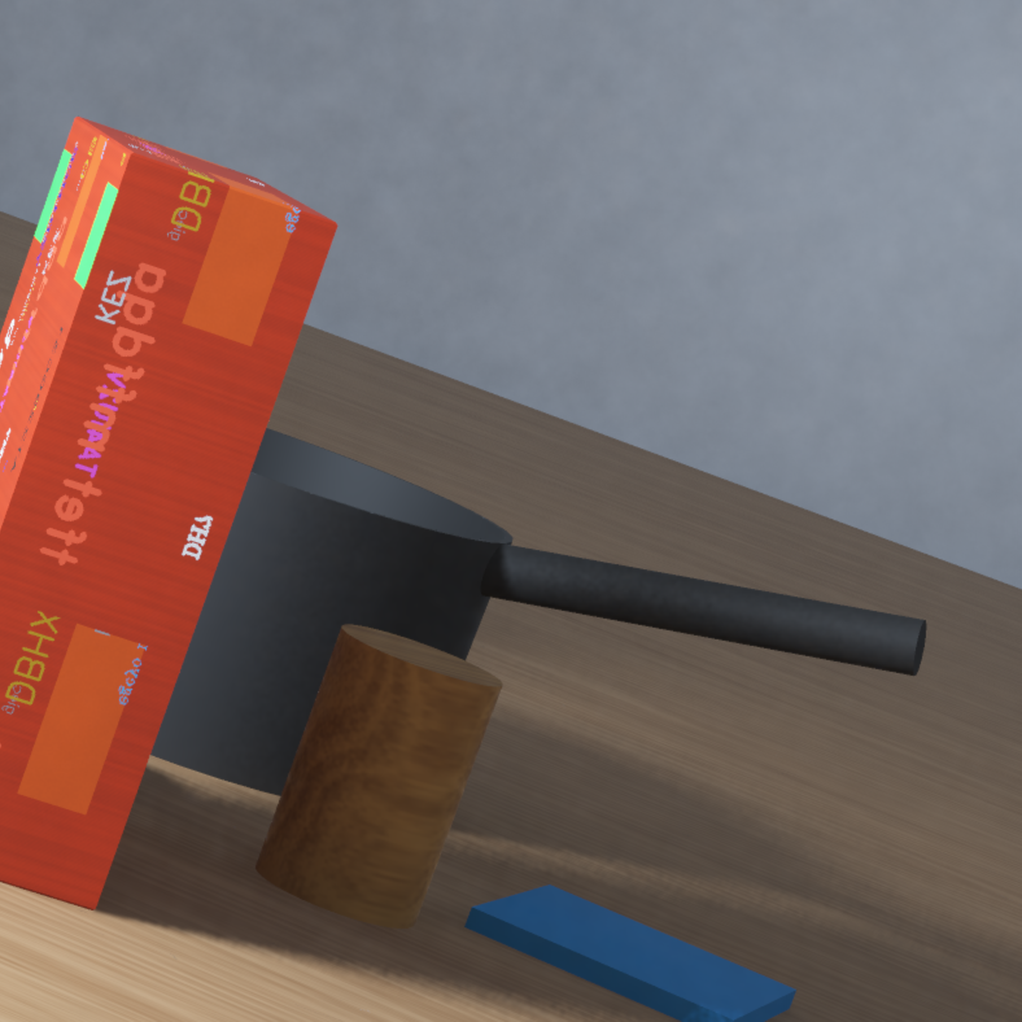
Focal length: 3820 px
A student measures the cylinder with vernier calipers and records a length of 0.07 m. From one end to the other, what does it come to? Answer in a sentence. The span of the cylinder along its longest direction is 0.07 m.
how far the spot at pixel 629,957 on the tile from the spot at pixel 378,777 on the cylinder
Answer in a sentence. A straight line from the spot at pixel 629,957 on the tile to the spot at pixel 378,777 on the cylinder would be 0.1 m long.
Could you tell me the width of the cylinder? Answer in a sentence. Measured across, the cylinder comes to 0.04 m.
